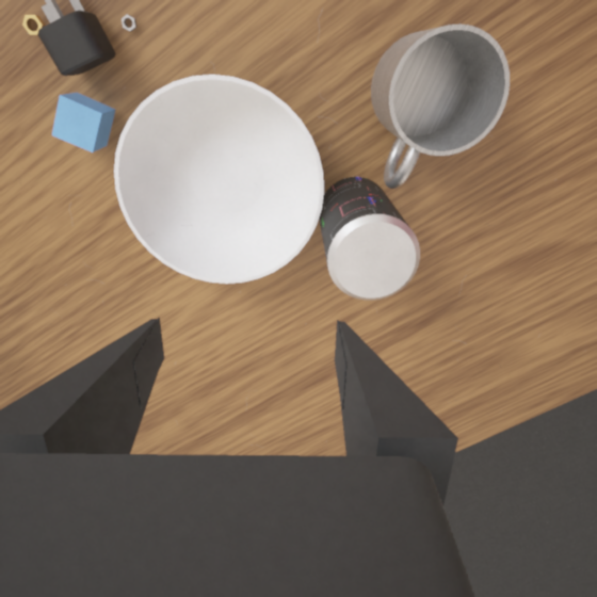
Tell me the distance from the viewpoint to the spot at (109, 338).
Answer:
~48.8 cm
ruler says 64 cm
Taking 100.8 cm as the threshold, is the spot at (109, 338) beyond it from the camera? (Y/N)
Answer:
N
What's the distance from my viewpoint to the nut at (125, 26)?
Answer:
~45.9 cm
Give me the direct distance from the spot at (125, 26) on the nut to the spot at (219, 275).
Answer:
~27.3 cm
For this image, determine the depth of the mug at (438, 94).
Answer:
~49.6 cm
